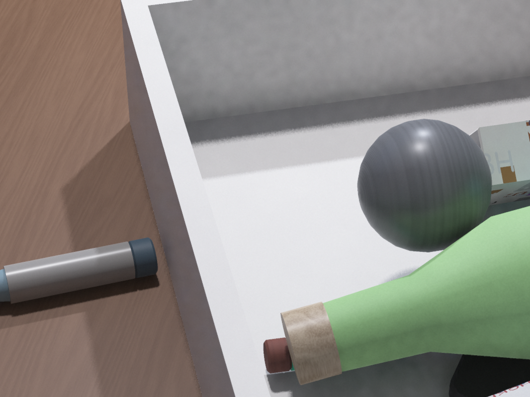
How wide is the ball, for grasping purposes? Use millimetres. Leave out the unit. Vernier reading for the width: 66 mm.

66

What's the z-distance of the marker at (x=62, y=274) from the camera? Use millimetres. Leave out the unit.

763

